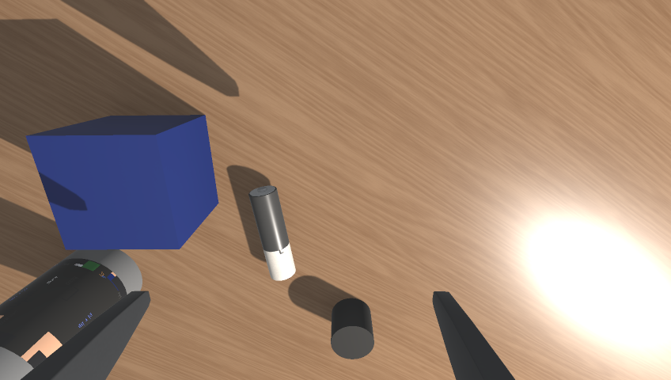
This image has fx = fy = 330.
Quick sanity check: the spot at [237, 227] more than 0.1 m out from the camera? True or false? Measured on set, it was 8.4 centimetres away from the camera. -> False.
